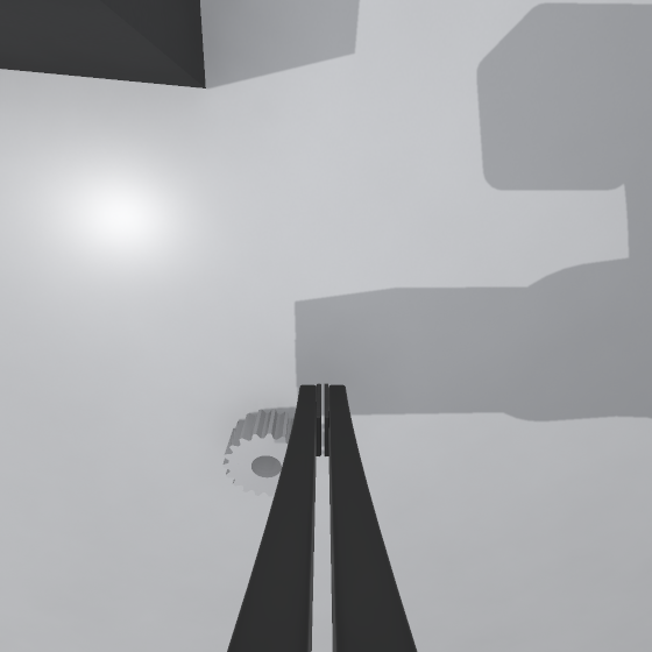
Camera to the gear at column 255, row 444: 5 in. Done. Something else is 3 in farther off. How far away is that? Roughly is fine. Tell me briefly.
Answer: It works out to 8 in.
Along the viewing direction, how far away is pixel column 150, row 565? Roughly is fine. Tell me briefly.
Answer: It's 7 in away.
